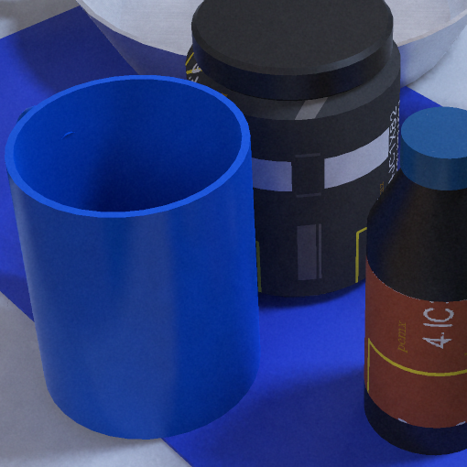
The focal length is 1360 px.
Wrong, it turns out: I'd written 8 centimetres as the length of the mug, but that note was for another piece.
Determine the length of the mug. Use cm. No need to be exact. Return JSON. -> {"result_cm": 14}
